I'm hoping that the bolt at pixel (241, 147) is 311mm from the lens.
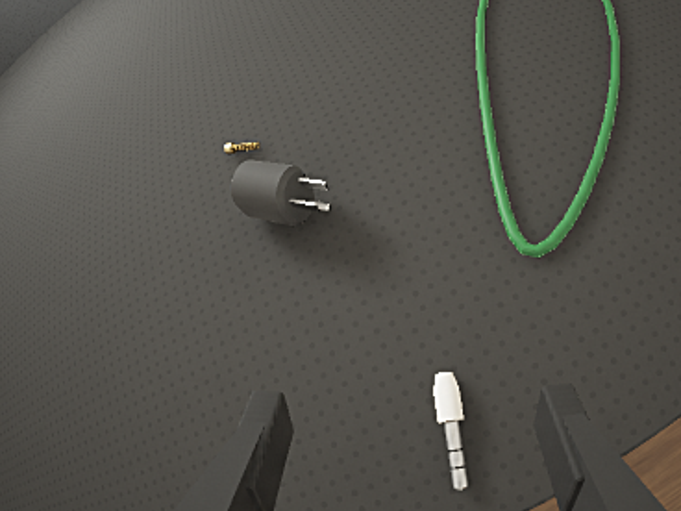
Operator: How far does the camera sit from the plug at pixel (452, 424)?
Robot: About 164mm.
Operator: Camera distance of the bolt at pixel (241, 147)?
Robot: Around 279mm.
